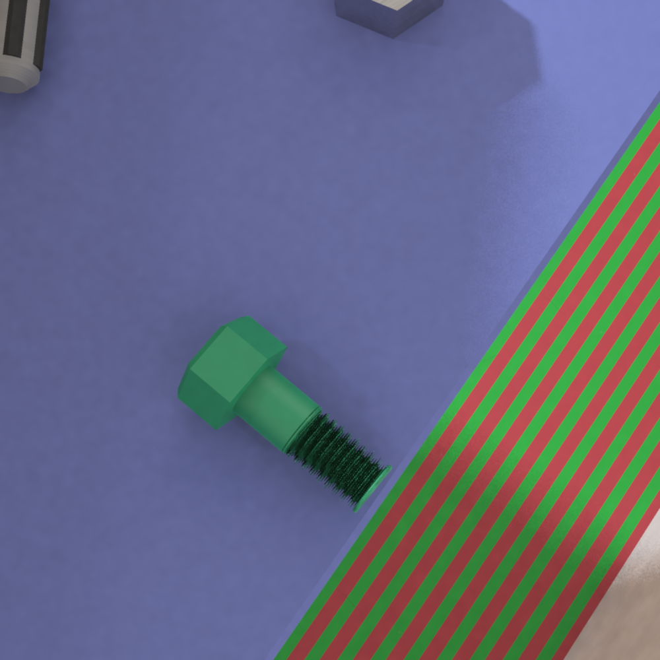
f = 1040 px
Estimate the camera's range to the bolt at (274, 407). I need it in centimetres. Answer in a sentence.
It's roughly 26.6 cm from the lens.
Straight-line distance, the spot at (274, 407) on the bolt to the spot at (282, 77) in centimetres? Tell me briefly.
~10.2 cm
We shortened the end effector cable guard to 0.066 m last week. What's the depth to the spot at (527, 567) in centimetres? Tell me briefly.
Depth: 90.9 cm.
